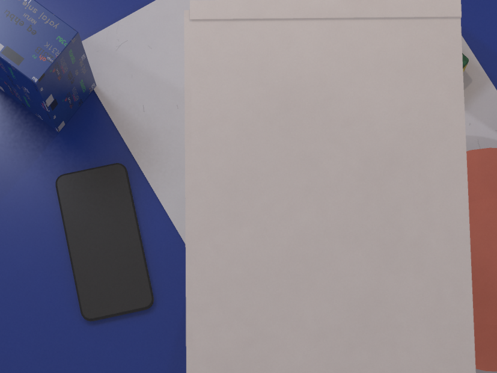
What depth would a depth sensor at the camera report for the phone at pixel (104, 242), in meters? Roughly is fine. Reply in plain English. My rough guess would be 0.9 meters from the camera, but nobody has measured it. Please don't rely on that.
The depth is 1.5 meters.
